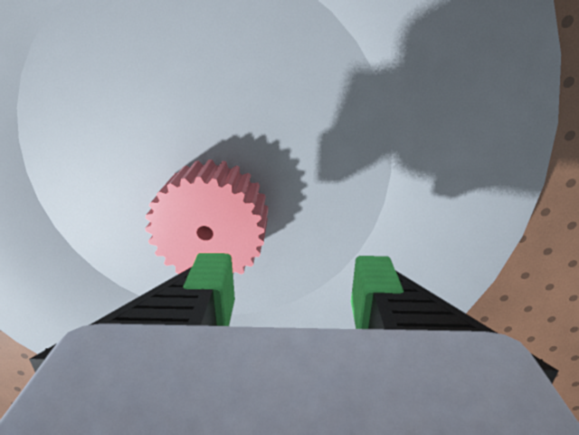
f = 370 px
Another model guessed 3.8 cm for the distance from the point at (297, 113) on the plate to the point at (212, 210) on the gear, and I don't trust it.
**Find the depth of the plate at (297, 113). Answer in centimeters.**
14.6

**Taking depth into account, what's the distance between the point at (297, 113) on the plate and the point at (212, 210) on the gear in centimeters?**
5

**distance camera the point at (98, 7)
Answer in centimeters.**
13.1

